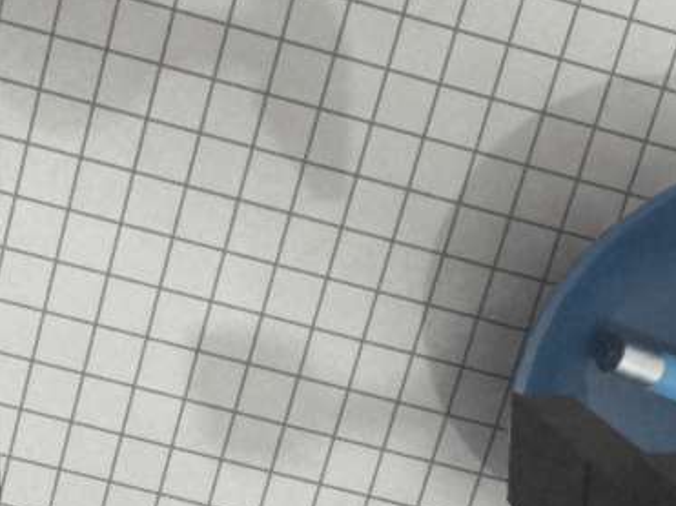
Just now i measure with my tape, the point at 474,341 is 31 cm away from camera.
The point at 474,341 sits 31 cm from the camera.
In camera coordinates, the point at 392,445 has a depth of 31 cm.
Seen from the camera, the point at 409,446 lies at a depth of 31 cm.
